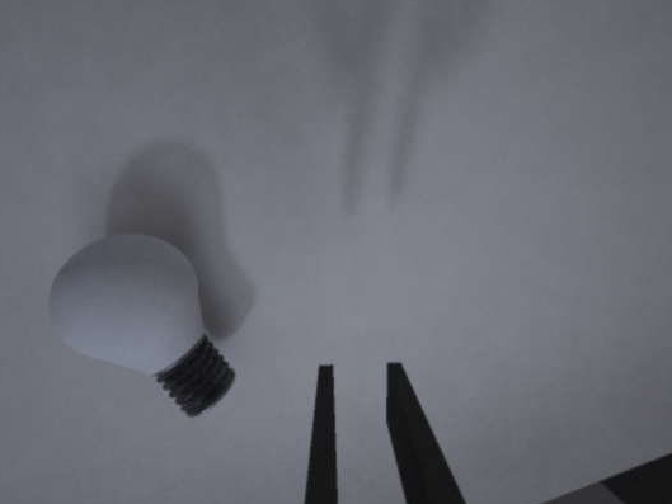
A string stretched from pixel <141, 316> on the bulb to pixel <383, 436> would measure 16 cm.
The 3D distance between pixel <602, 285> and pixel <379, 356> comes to 16 cm.
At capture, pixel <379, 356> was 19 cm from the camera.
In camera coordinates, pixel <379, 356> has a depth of 19 cm.
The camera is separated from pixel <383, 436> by 20 cm.
